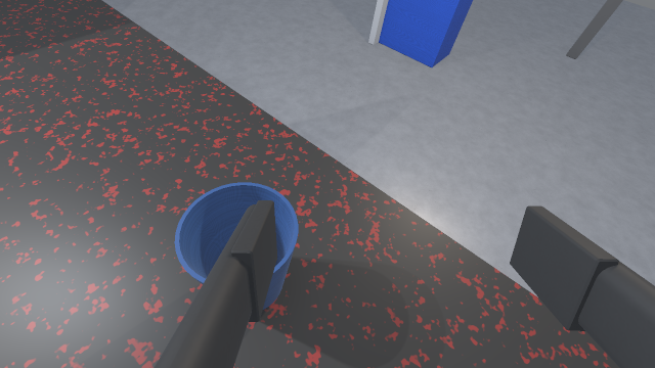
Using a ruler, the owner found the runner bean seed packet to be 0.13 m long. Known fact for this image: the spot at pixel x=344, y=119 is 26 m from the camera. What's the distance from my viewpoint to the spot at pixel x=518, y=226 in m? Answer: about 1.133 m
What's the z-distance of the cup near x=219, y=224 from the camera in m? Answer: about 0.265 m
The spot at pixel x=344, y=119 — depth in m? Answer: I think there's been a mix-up: it looks like 1.422 m, not 26 m.
